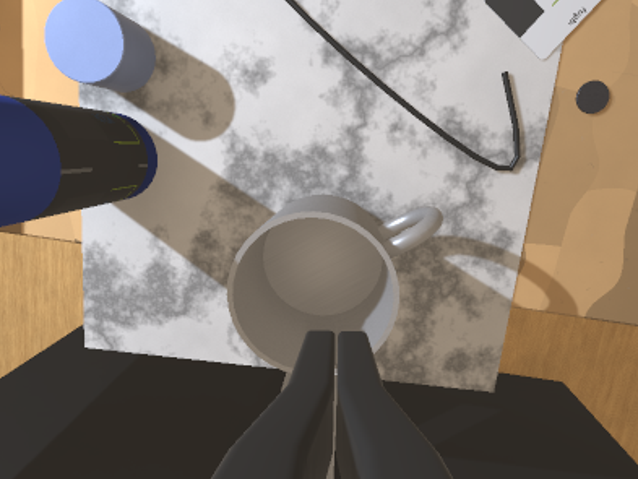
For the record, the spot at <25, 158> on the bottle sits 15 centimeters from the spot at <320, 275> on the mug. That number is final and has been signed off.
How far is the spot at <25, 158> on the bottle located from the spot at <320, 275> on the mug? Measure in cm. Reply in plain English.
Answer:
I'll go with the given 15 centimetres.
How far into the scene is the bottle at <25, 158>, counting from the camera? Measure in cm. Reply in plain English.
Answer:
It's 15.2 centimetres away.
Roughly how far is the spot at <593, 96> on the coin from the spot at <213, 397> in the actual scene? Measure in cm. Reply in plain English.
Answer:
I get 56.5 centimetres.
